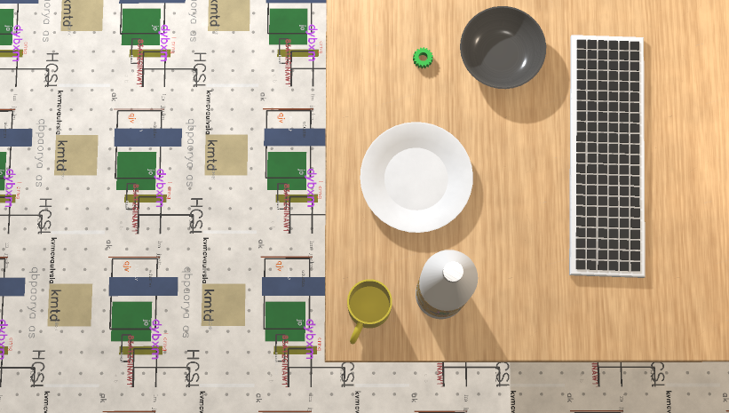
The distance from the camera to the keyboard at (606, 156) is 2.17 m.
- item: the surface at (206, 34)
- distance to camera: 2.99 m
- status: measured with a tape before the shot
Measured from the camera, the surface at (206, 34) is 2.99 m away.
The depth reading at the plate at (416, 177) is 2.17 m.
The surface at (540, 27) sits 2.18 m from the camera.
